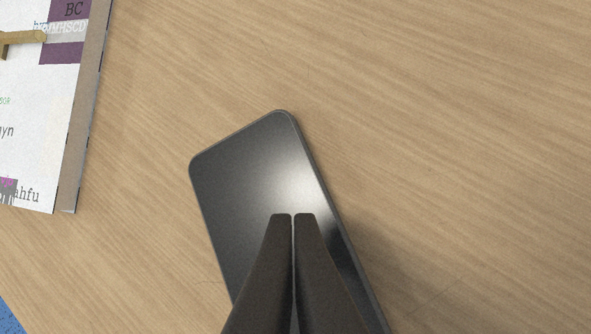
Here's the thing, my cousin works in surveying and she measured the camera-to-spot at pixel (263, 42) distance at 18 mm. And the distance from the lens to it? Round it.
Roughly 18 centimeters. The 18 mm figure must have the wrong number or unit.
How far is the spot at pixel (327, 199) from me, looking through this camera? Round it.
approximately 15 centimeters
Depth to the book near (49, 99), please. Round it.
approximately 21 centimeters
